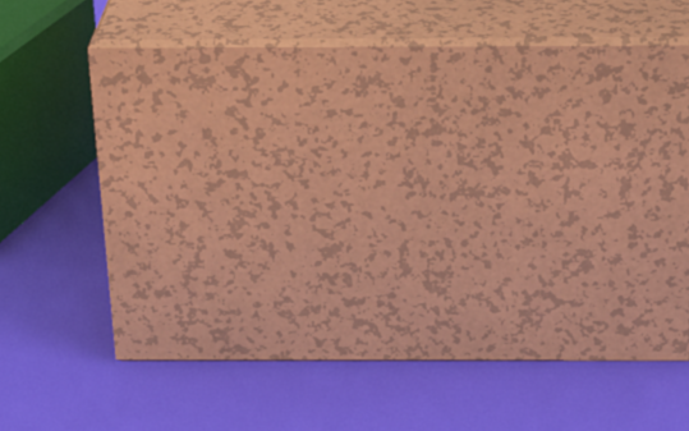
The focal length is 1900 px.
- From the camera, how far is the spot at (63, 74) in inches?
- 11.6 in
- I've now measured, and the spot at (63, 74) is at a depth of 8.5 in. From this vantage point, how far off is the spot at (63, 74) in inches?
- 8.5 in
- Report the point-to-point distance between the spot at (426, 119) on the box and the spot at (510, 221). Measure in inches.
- 0.5 in
